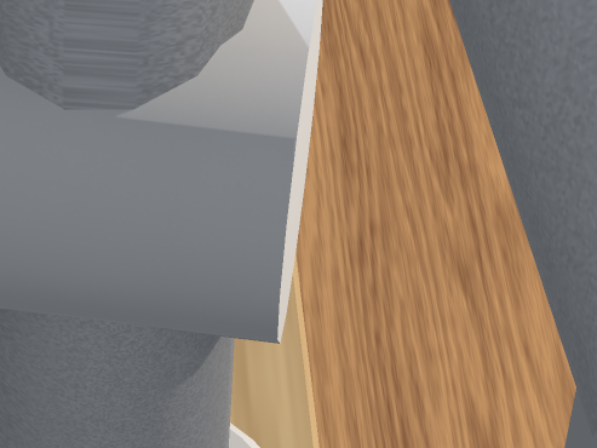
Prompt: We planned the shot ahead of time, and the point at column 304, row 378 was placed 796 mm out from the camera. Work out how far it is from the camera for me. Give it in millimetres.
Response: 796 millimetres

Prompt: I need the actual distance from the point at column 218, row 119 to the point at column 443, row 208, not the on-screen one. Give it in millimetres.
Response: 1702 millimetres

